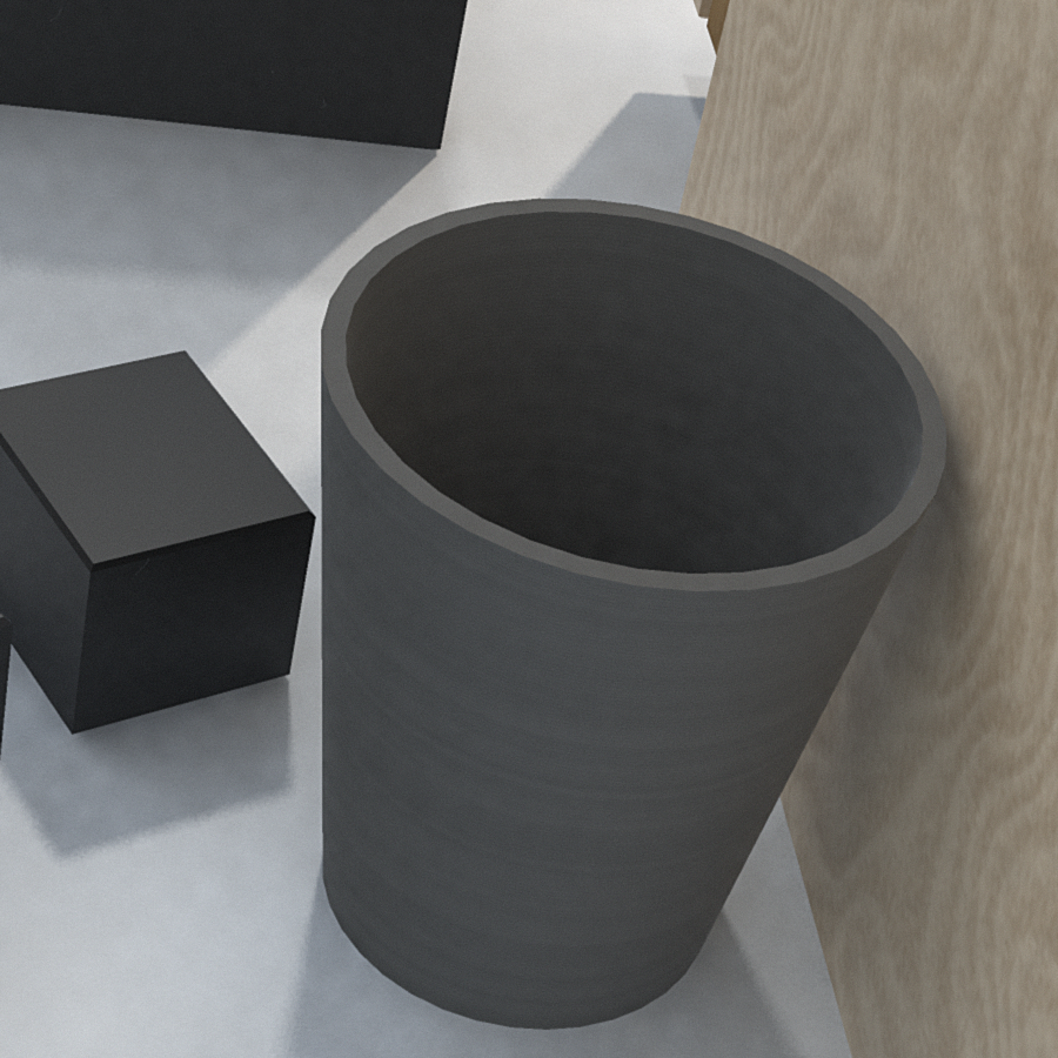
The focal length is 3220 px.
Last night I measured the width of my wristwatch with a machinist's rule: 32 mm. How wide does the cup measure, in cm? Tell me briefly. Roughly 6.8 cm.
